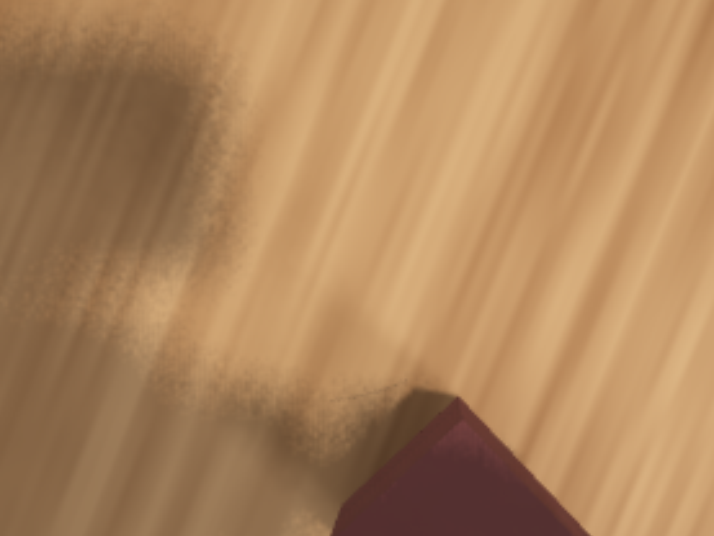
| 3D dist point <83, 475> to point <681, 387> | 11.8 centimeters |
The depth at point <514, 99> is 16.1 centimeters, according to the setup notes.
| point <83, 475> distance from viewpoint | 16.9 centimeters |
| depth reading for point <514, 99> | 16.1 centimeters |
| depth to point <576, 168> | 16 centimeters |
